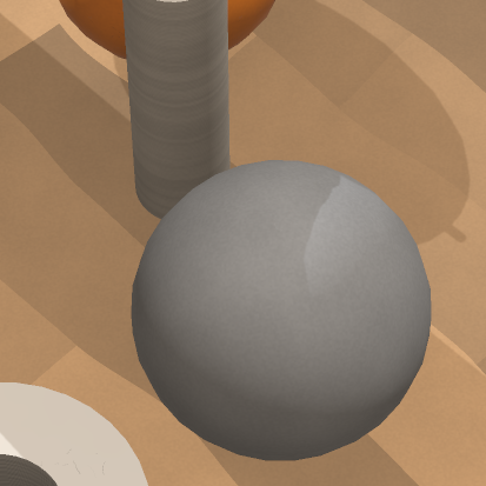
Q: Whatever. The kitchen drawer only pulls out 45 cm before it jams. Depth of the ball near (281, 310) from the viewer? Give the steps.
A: True size ~ 6.5 cm
Edge pixels: (175, 417), (386, 206)
Size in the image = sqrt((386 - 175)**2 + (417 - 206)**2) = 298 px
Focal length ~ 2560 px
Depth = focal length * true size / size in the image = 2560 * 6.5 / 298 = 55.8 cm
